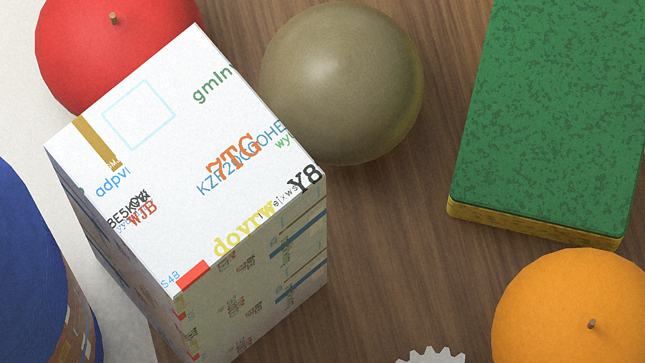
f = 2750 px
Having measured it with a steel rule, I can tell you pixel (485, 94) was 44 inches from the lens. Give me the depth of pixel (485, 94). 44 inches
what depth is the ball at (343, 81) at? About 42.9 inches
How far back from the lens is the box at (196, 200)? About 36.5 inches
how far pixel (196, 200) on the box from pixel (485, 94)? About 8.8 inches
